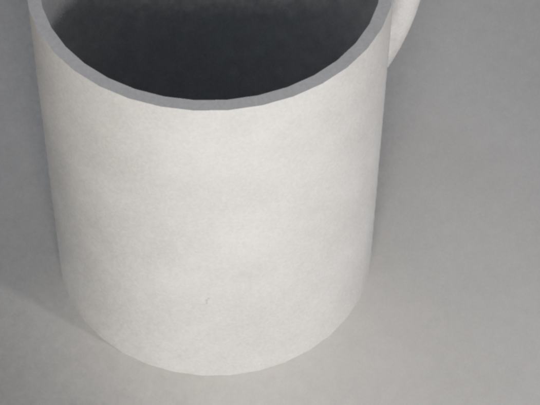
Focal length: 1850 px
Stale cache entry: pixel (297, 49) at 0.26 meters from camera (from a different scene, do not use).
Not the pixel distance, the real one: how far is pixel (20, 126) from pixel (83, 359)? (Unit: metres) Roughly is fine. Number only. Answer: 0.08
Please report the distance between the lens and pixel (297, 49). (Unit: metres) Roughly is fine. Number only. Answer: 0.48
